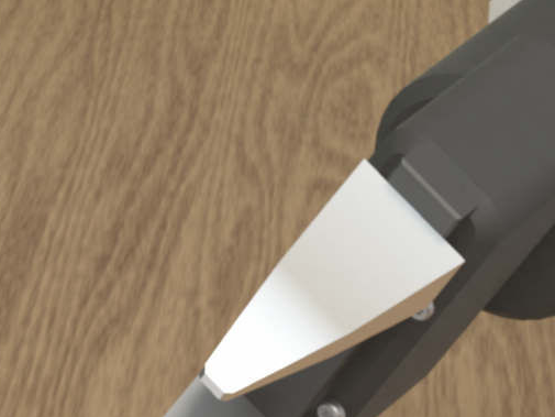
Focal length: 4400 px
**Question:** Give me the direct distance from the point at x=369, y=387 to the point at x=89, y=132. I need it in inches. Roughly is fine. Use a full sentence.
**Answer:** The 3D distance between the point at x=369, y=387 and the point at x=89, y=132 comes to 29 in.

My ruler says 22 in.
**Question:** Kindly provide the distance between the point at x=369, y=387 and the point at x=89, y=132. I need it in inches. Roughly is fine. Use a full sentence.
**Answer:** In the real scene, the point at x=369, y=387 and the point at x=89, y=132 are separated by 22 in, point to point.

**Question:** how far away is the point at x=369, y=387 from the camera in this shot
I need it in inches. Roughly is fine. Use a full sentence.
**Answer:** The point at x=369, y=387 has a depth from the camera of 22 in.

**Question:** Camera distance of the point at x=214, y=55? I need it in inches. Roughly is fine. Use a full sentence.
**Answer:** The point at x=214, y=55 sits 47 in from the camera.

